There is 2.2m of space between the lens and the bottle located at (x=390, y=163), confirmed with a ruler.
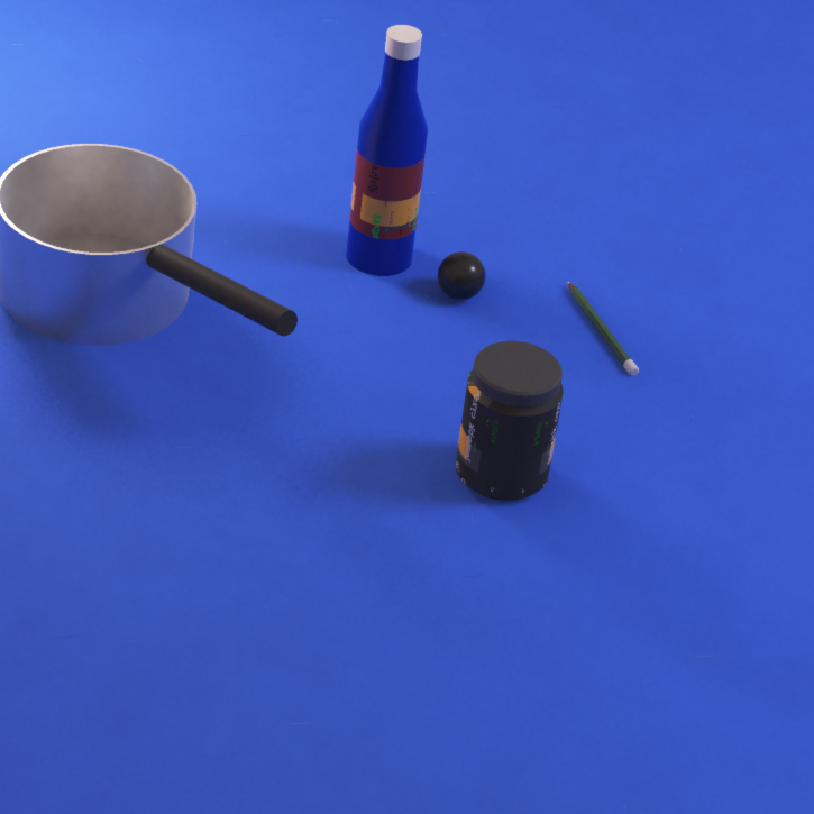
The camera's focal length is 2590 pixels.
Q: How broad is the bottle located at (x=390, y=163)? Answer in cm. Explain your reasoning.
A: Depth ≈ 220.0 cm (given)
Endpoints: (357, 146), (425, 154)
Span in pixels = √((425 - 357)² + (154 - 146)²) = 68 px
Real span = depth · span in pixels / focal length = 220.0 · 68 / 2590 = 5.8 cm
